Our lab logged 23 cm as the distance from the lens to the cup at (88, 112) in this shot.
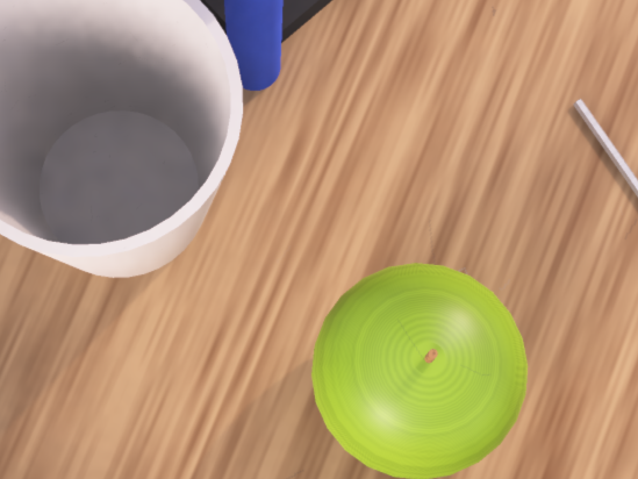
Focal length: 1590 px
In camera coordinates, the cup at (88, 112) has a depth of 23 cm.
